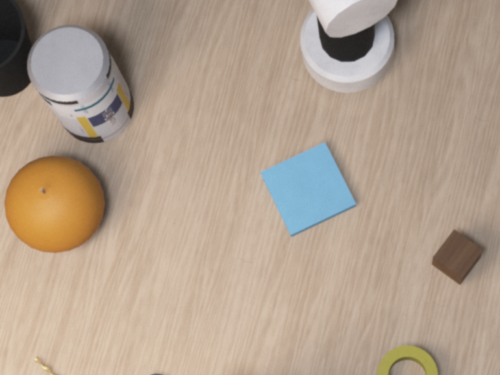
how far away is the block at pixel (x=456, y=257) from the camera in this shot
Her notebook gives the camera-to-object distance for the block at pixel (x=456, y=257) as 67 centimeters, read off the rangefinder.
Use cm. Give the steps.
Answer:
Distance from the camera ≈ 67.0 cm (your figure)
There's nothing to calculate: the depth is 67.0 cm.
